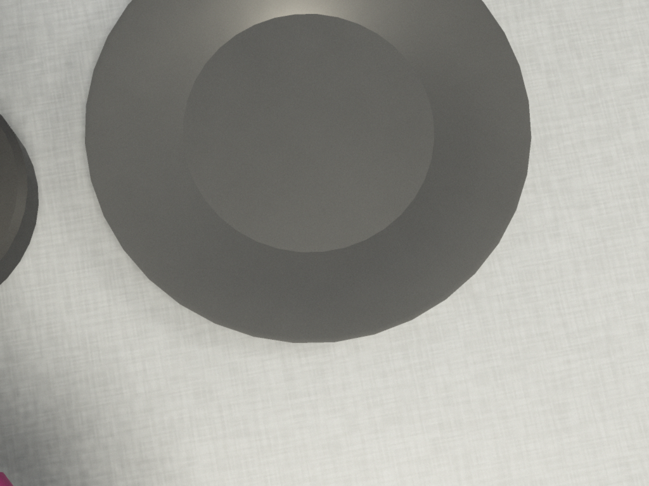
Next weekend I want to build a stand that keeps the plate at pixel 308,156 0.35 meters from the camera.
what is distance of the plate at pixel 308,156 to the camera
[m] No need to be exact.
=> 0.62 meters from the camera.
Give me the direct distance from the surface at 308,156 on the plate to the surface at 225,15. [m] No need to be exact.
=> Roughly 0.1 meters.
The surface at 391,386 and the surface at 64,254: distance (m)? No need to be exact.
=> Straight line: 0.19 meters.
